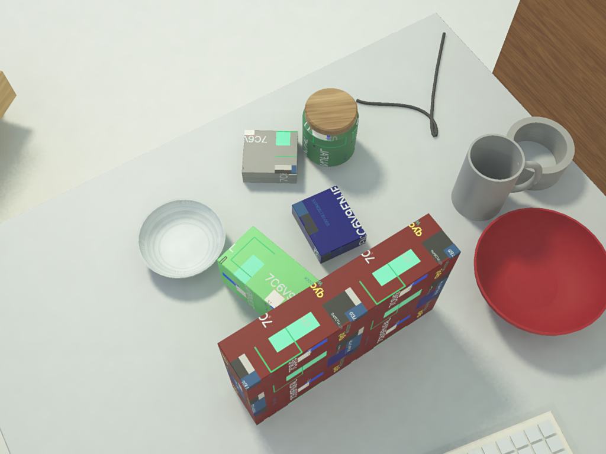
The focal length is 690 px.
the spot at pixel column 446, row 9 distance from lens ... 225.1 cm
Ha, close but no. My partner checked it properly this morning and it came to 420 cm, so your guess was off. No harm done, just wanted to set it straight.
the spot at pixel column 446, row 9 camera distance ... 420 cm
